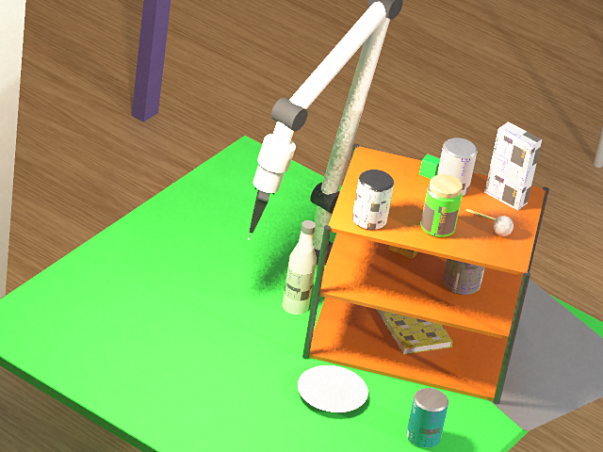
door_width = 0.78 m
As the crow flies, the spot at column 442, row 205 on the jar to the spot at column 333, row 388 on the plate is 0.48 m.
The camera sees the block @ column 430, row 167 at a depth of 5.12 m.
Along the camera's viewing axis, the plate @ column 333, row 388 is 5.08 m out.
